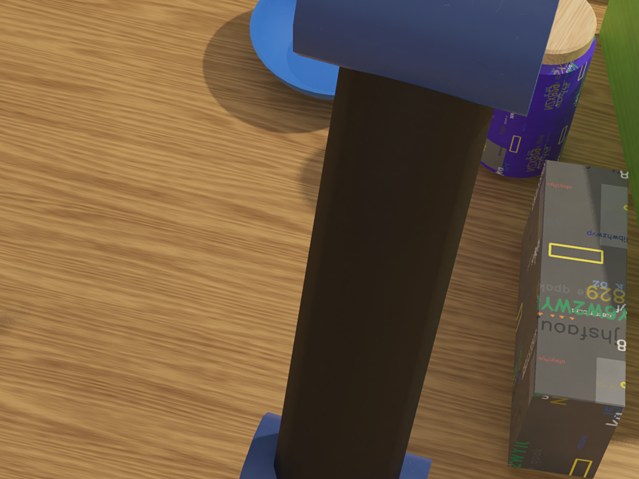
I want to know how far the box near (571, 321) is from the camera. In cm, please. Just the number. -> 108.2
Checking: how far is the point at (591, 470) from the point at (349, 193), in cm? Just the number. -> 44.9
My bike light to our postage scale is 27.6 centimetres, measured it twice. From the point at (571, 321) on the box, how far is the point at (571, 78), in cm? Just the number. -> 19.5
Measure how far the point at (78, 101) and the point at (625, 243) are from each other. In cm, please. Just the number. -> 43.3
